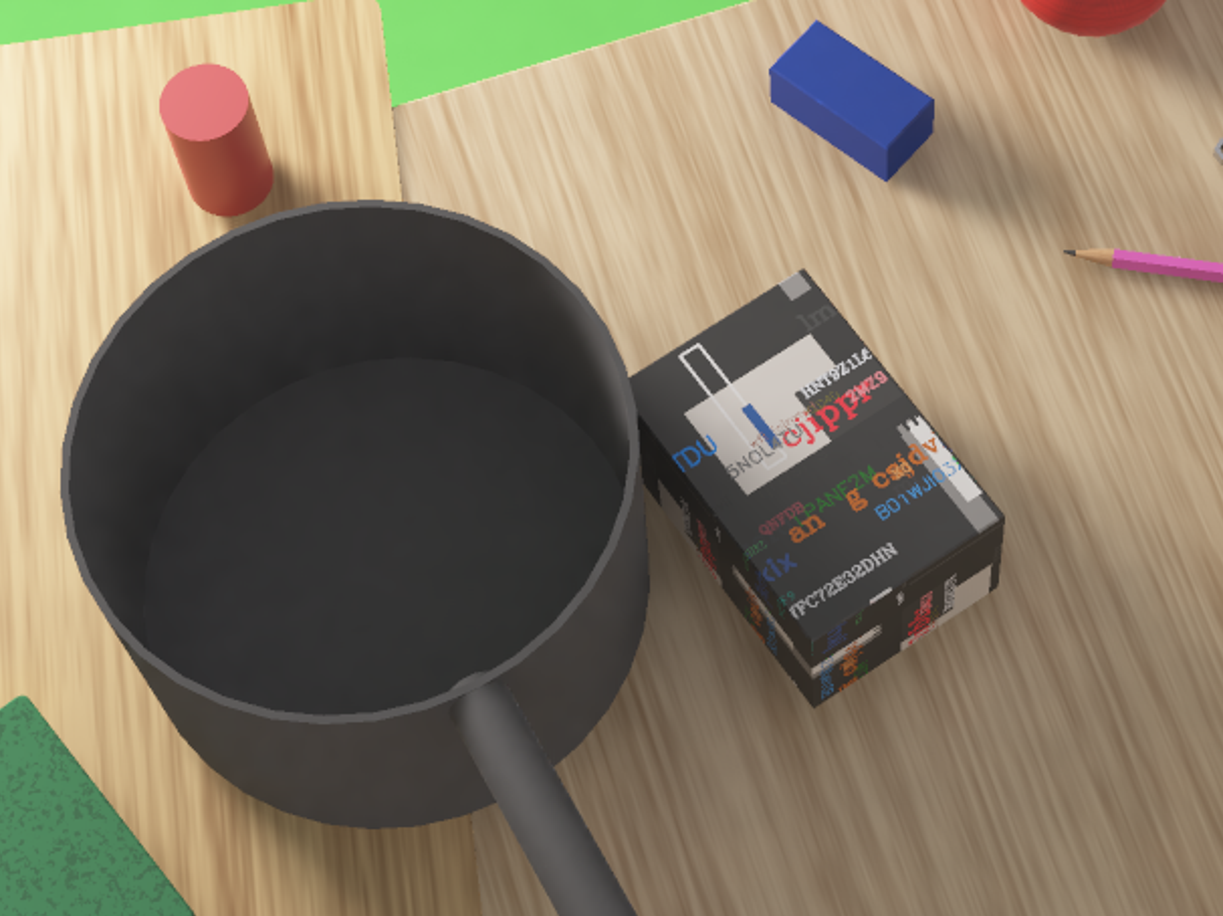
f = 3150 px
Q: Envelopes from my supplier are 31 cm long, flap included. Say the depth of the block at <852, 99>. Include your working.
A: Real span ≈ 6.5 cm
Edges: (783, 53), (917, 146)
Span in the image = √((917 − 783)² + (146 − 53)²) = 163 px
Depth = focal length × real span ÷ span in the image = 3150 × 6.5 ÷ 163 = 125.6 cm
